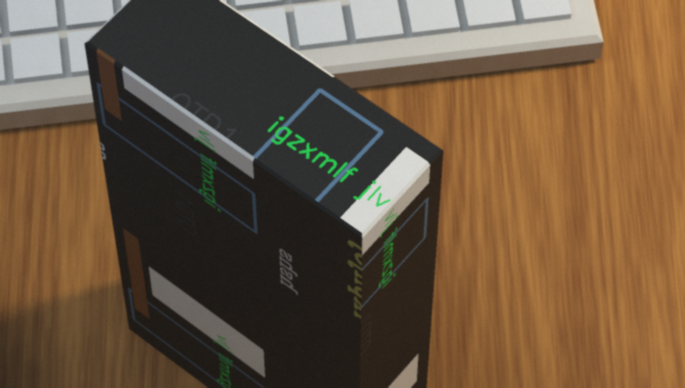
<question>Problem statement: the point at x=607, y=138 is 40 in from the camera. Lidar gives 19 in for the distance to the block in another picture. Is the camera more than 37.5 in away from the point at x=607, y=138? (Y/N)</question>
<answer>Y</answer>
